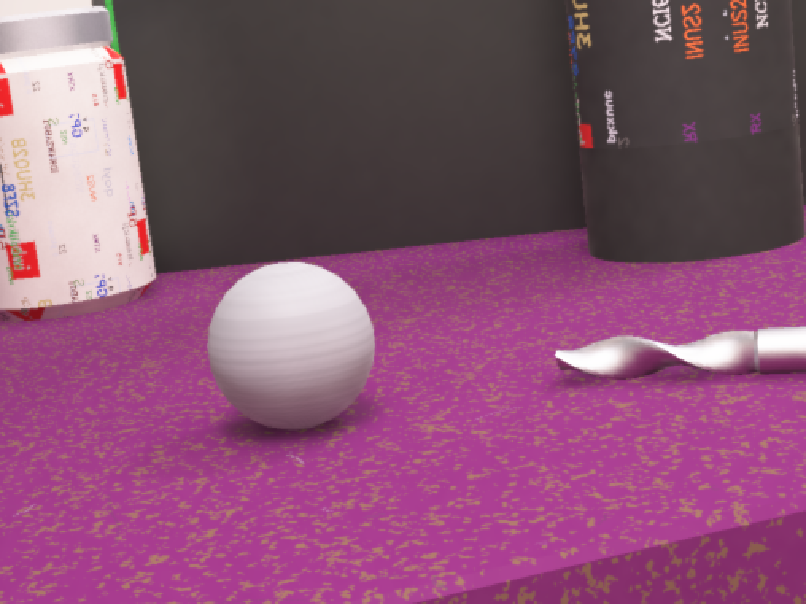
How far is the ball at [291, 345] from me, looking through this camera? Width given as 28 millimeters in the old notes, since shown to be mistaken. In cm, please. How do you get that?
Actual span ≈ 3.8 cm
Endpoints: (209, 345), (374, 345)
Apparent span = 374 − 209 = 165 px
Focal length ≈ 1500 px
Distance from the camera = focal length × actual span / apparent span = 1500 × 3.8 / 165 = 34.5 cm
